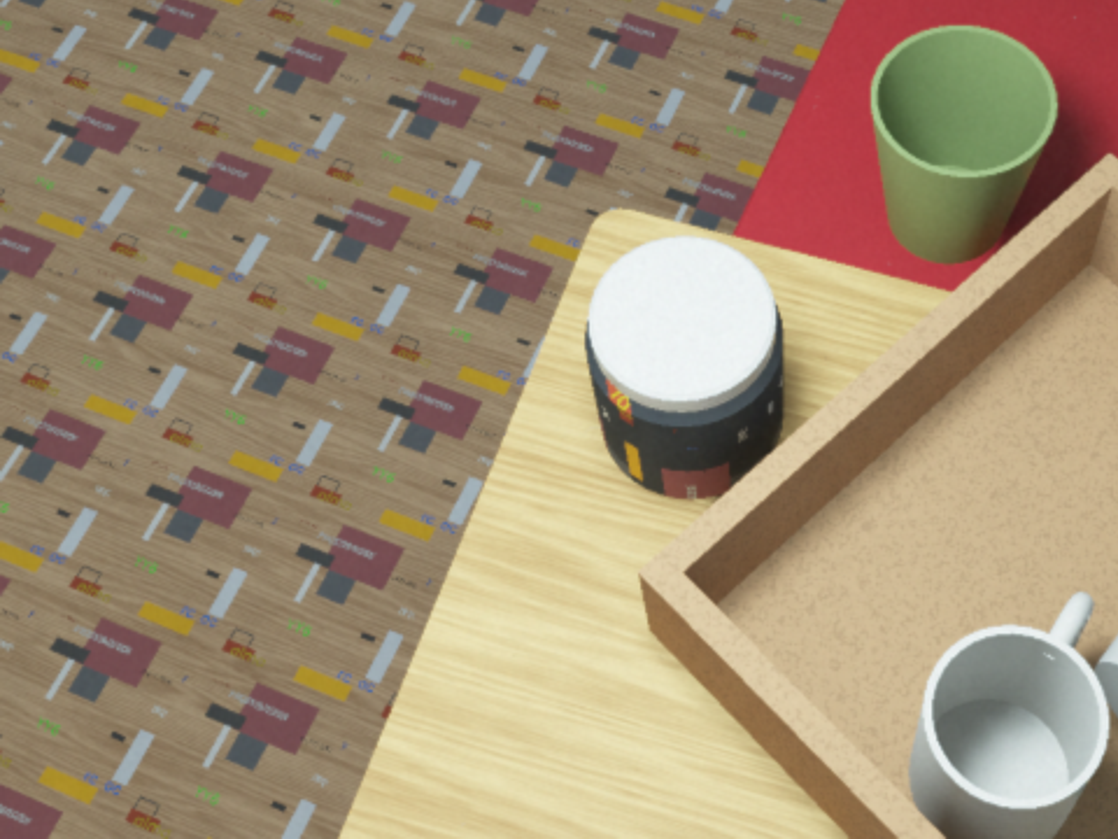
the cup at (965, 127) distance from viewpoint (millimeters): 896
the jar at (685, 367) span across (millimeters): 84
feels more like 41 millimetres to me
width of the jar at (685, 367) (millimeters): 84
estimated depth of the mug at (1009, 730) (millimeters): 770
